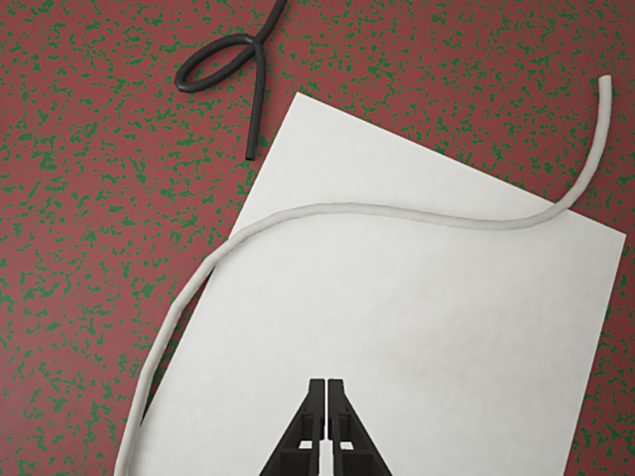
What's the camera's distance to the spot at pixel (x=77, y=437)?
16.2 centimeters

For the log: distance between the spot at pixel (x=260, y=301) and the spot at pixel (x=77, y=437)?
10.7 centimeters

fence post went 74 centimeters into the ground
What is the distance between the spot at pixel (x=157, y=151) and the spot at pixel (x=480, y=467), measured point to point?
24 centimeters

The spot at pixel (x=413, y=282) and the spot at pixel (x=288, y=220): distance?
7.7 centimeters

